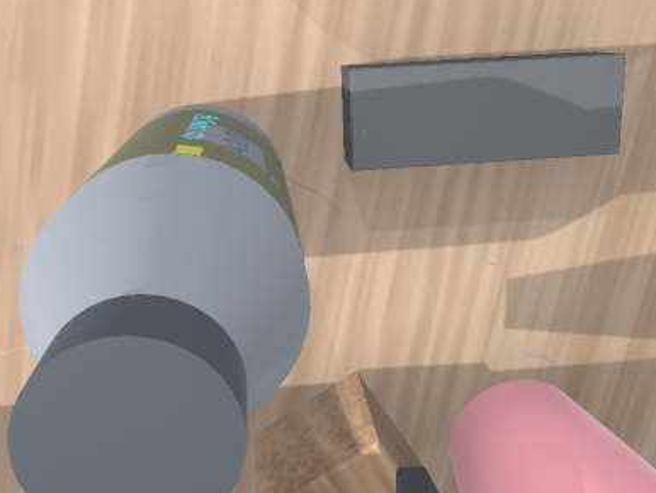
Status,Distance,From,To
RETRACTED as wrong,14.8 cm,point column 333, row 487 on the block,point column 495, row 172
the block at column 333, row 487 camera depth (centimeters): 20.7
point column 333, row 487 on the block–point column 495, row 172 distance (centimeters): 11.1
